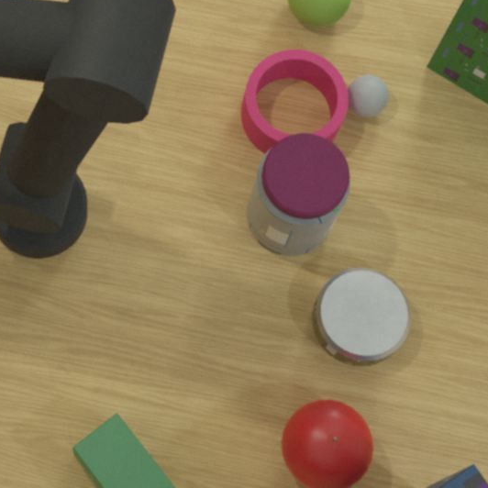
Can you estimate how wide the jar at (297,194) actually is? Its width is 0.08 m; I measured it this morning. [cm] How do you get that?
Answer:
True size ≈ 8.0 cm (given)
No estimate is needed, so the answer is 8.0 cm.
